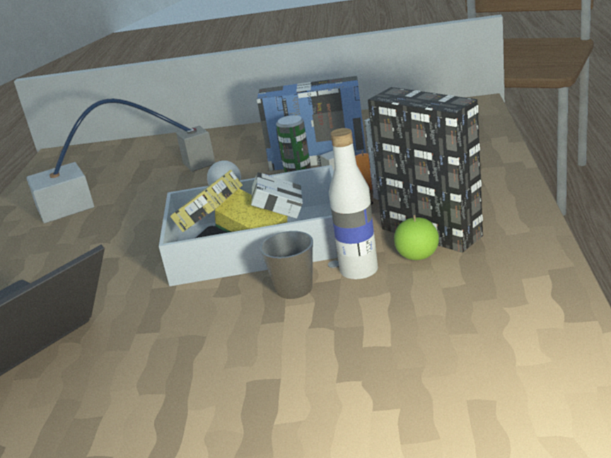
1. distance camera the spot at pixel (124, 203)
1572 mm
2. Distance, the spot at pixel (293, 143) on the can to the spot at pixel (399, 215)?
291 mm
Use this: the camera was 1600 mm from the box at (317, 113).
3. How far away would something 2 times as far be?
3200 mm
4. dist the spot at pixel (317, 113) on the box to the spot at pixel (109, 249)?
501 mm
